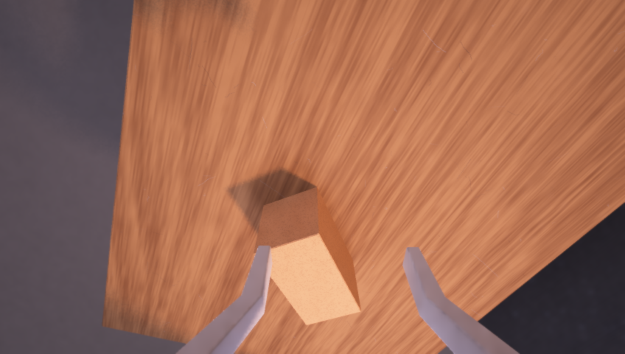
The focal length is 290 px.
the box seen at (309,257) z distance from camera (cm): 26.3
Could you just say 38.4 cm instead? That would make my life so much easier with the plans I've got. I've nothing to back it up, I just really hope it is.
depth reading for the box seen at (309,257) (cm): 26.3
